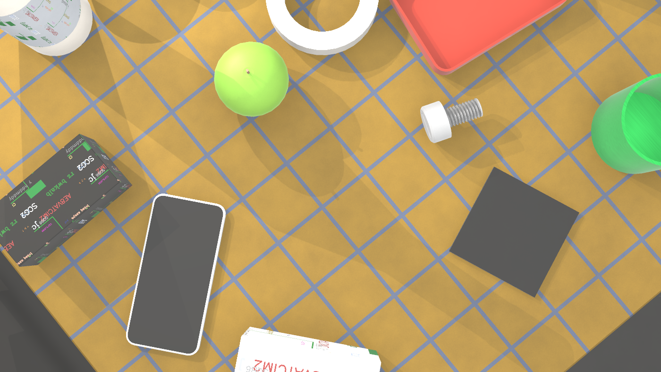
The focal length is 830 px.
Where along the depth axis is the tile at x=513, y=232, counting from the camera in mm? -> Maybe 829mm.
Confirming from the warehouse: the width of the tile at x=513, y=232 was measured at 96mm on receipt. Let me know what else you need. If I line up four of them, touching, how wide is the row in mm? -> It works out to 384mm.
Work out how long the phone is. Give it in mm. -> 151mm.
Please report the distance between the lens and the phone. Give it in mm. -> The depth is 821mm.
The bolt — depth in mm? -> Depth: 800mm.
